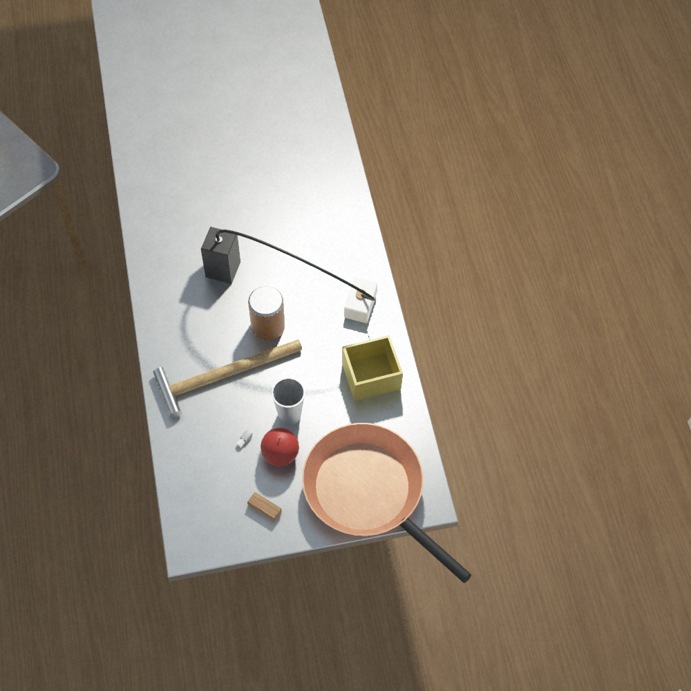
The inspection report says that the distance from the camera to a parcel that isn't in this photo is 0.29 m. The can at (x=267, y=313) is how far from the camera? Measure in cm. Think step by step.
Actual size ≈ 7.2 cm
Opposite edges: (249, 314), (284, 312)
Size in pixels = √((284 - 249)² + (314 - 312)²) = 35 px
Focal length ≈ 1130 px
Distance from the camera = focal length · actual size / size in pixels = 1130 · 7.2 / 35 = 232.5 cm
